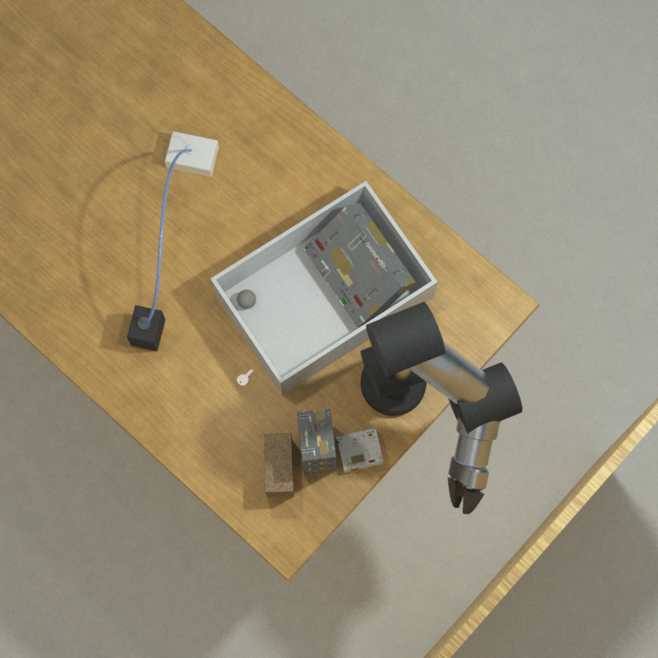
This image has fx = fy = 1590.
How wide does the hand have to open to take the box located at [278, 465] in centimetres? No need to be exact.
6 cm

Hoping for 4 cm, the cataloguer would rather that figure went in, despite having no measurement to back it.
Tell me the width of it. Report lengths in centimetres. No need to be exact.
6 cm

